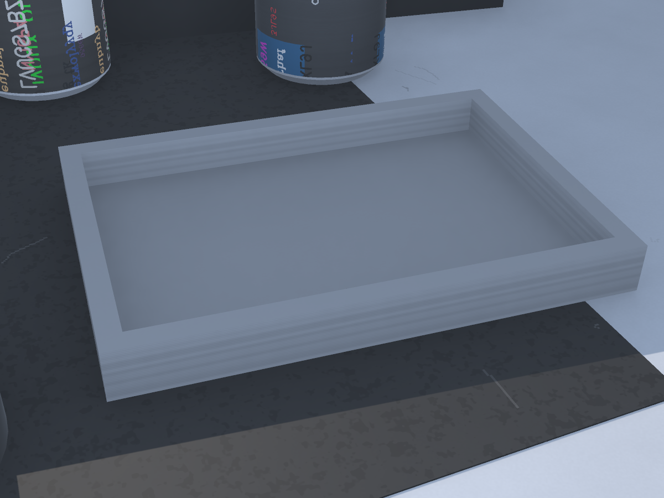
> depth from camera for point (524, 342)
25cm
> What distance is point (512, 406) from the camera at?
23cm
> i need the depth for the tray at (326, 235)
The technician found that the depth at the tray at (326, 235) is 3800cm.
Roughly 28cm. The 3800cm figure must have the wrong number or unit.
